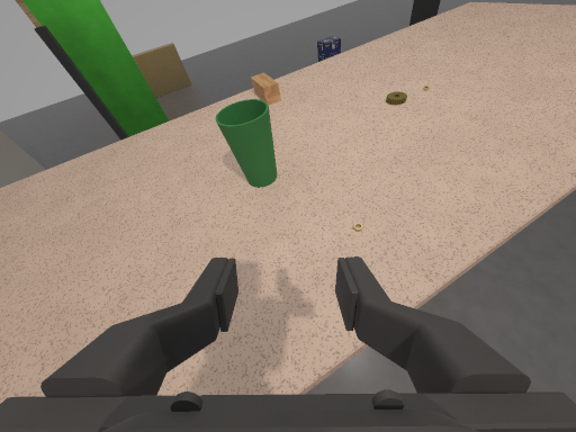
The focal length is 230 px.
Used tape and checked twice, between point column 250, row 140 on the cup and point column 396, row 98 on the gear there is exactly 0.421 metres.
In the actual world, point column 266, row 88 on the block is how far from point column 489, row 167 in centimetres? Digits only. 56.1
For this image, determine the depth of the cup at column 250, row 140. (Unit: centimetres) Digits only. 37.5
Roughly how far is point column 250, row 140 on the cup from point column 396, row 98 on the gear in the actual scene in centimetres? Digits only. 42.1
